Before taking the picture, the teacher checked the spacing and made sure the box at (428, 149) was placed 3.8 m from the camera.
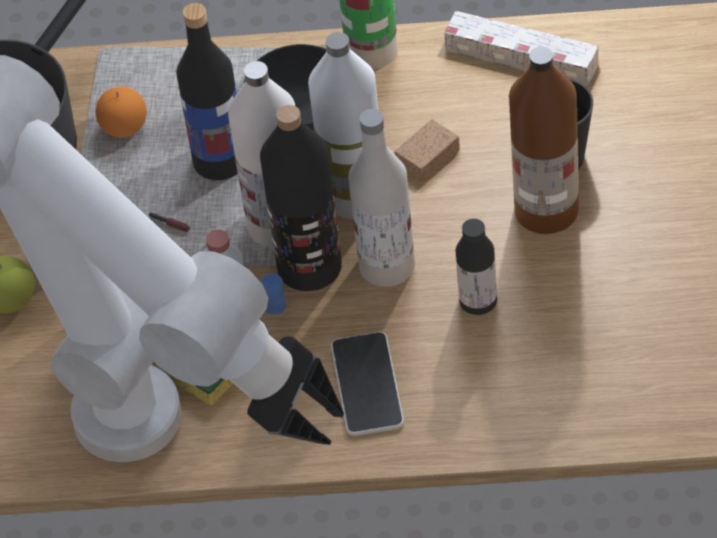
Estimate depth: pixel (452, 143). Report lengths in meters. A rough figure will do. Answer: ~3.8 m
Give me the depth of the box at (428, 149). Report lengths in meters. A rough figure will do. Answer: 3.8 m
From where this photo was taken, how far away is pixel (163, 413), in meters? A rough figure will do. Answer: ~3.6 m
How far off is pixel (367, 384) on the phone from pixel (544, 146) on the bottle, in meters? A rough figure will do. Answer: ~0.4 m
